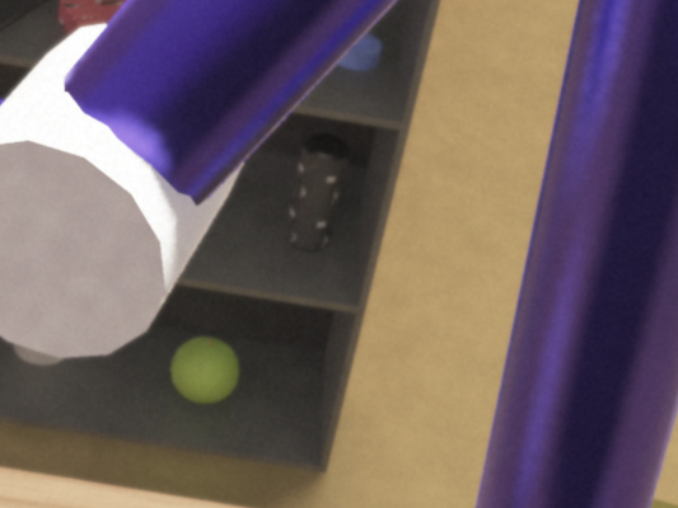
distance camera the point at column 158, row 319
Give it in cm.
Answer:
Approximately 220 cm
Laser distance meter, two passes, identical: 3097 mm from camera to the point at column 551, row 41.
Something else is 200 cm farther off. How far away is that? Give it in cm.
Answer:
509.7 cm
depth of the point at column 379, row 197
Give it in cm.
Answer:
Approximately 186.3 cm
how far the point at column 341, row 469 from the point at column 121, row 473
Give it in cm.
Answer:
Approximately 26.8 cm
